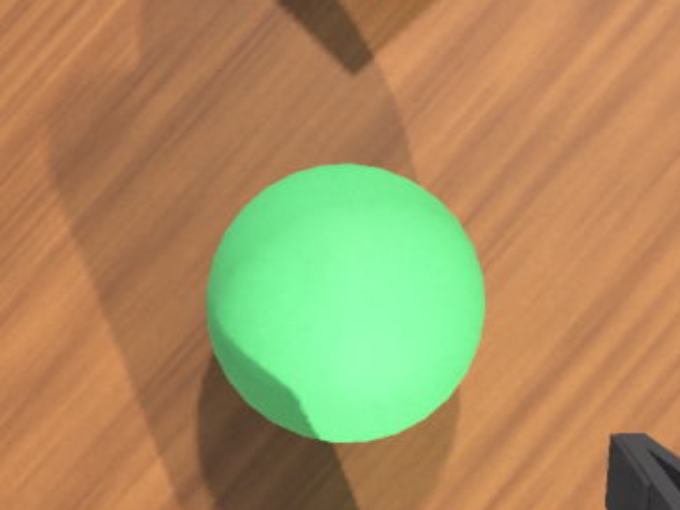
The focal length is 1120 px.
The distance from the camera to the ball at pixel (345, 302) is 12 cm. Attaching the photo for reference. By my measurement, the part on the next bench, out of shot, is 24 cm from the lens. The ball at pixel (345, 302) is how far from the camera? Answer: 12 cm.
